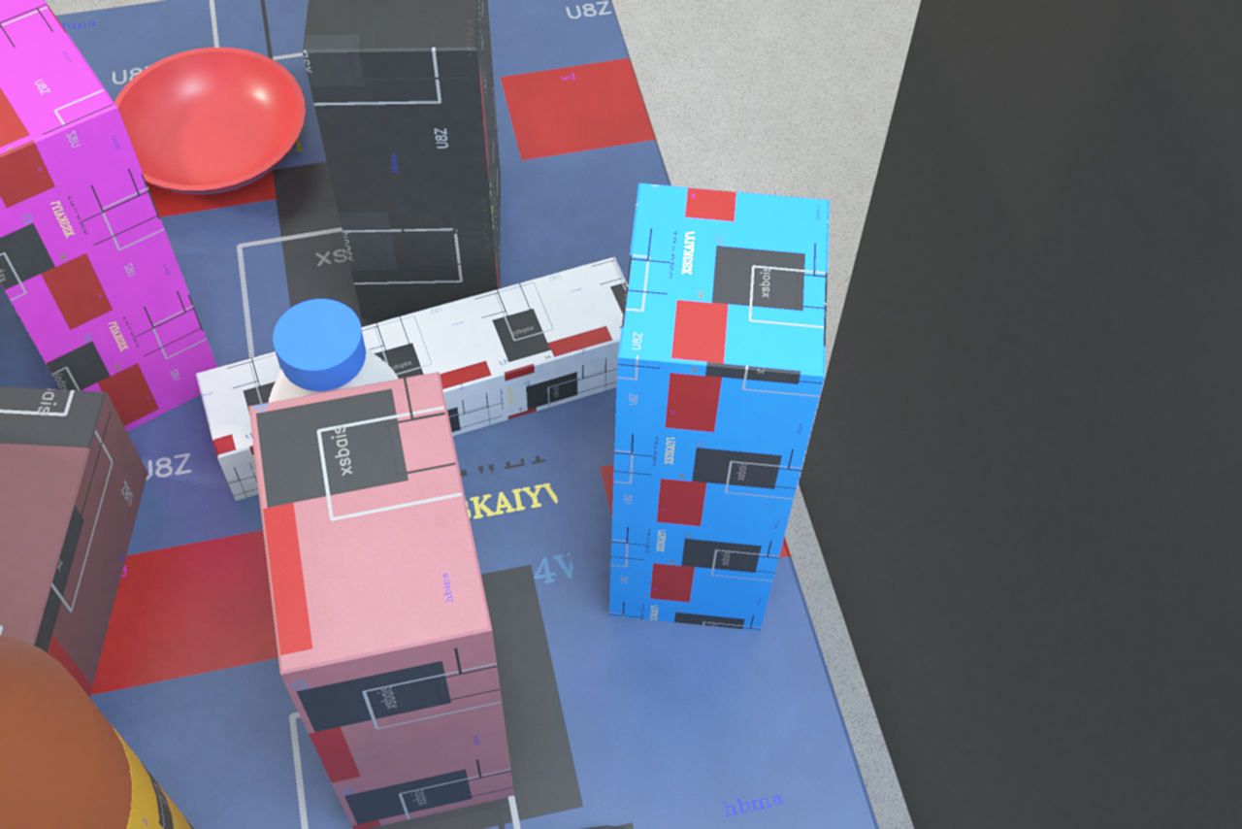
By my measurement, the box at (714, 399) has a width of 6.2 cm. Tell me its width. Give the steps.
Real size = 6.2 cm (as stated)
Answer: 6.2 cm
